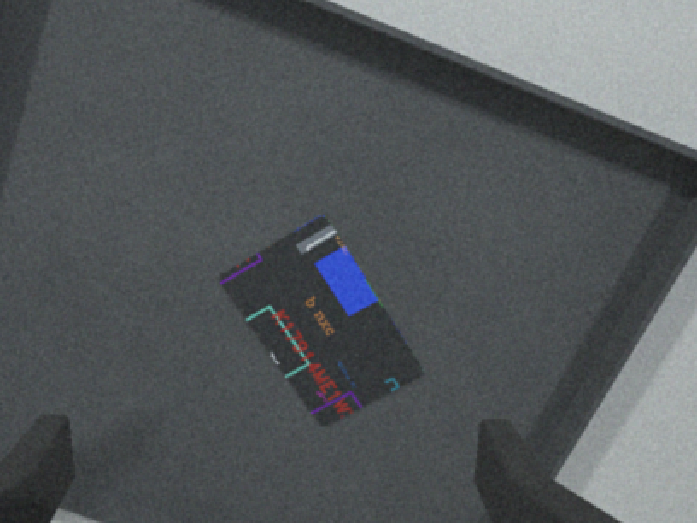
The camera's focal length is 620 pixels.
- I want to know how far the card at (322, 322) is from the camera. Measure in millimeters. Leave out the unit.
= 269
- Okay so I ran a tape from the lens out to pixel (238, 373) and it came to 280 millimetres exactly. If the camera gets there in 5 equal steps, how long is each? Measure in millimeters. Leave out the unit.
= 56
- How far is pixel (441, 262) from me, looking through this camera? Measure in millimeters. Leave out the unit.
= 267
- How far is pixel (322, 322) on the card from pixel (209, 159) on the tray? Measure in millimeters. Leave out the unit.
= 85
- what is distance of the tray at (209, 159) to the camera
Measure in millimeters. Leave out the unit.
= 247
